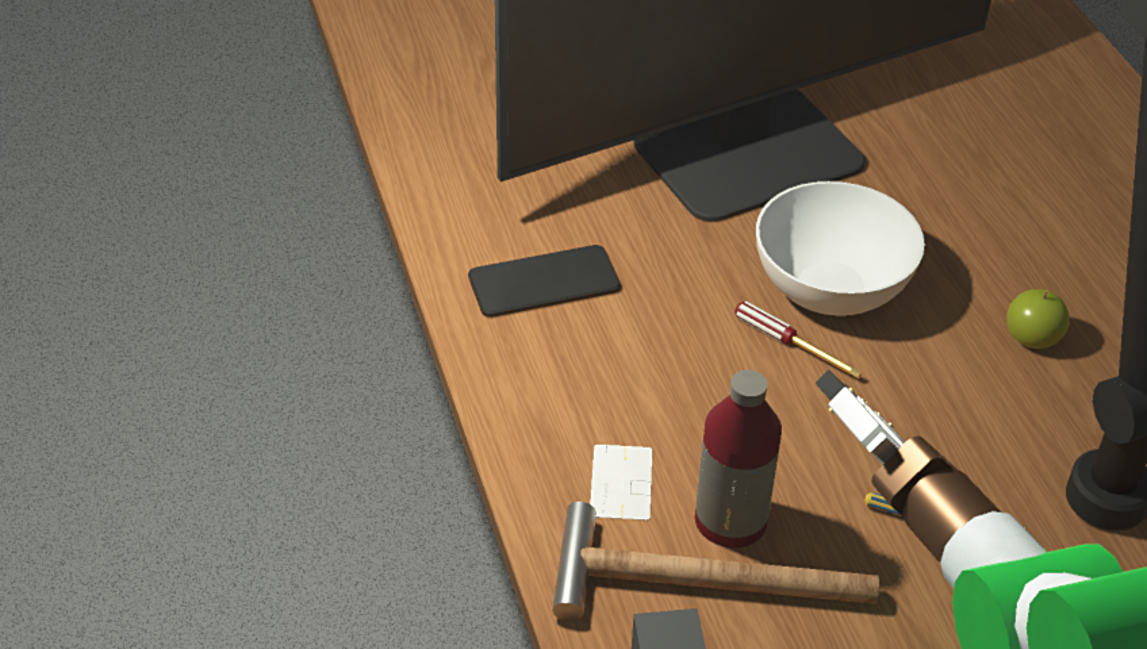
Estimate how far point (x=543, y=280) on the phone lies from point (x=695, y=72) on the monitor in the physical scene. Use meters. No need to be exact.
Roughly 0.3 metres in a straight line.
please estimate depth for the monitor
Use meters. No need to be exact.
The monitor sits about 1.8 metres away.
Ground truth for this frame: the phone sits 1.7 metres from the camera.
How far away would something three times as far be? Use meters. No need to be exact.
It works out to 5.1 metres.
